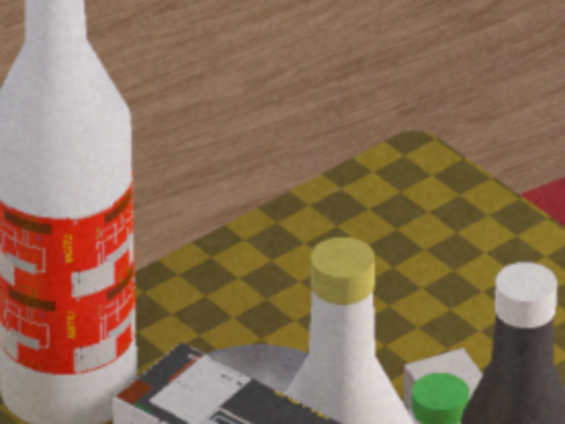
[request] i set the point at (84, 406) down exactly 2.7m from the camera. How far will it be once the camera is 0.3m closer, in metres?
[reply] 2.4m
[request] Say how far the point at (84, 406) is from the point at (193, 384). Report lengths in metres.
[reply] 0.46m
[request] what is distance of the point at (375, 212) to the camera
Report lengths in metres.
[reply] 2.88m
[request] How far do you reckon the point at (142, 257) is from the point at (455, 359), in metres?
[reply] 1.48m
